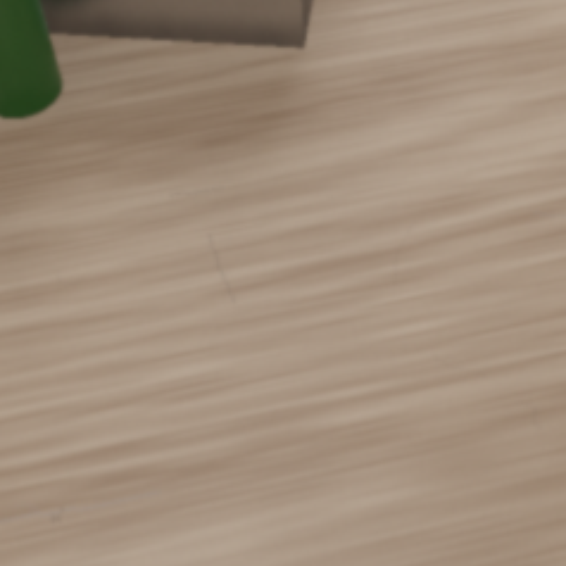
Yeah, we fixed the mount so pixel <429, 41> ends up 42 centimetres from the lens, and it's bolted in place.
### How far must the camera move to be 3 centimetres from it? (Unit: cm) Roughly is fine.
That would be 39 centimetres.

